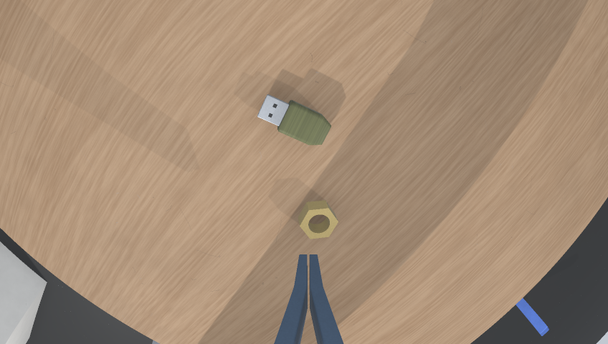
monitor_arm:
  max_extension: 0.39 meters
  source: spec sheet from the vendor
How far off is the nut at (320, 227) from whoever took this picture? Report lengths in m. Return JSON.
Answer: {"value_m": 0.181}
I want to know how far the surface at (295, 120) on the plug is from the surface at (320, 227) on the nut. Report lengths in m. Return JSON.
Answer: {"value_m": 0.067}
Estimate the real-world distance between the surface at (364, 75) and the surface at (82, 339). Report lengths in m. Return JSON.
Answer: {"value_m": 1.639}
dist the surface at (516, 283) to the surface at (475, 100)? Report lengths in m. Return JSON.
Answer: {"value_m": 0.199}
